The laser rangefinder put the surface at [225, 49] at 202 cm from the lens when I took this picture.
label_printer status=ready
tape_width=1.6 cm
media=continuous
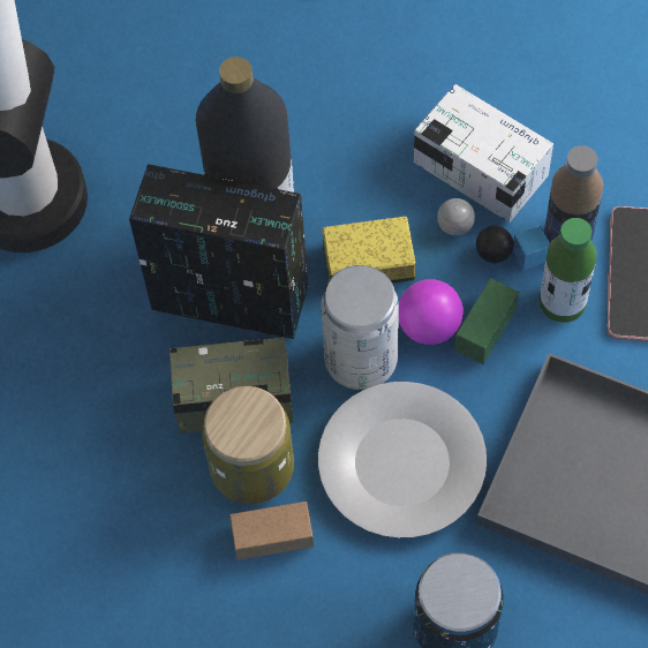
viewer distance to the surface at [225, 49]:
202 cm
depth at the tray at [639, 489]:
176 cm
